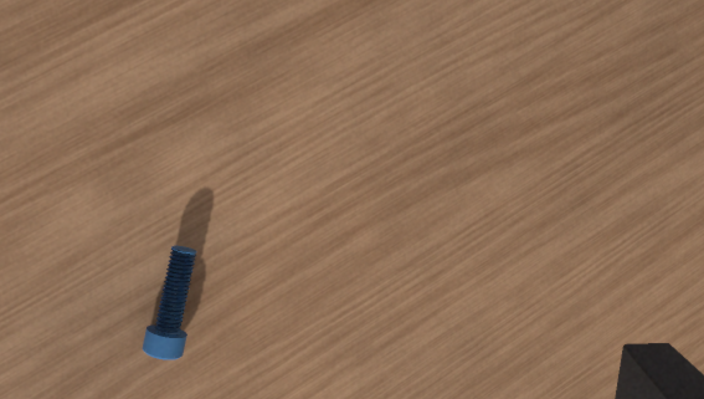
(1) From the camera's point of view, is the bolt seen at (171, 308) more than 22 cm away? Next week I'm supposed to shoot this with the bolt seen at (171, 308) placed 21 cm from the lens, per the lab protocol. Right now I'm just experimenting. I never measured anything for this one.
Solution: no
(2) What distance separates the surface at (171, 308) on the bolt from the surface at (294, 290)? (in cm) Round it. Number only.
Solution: 3
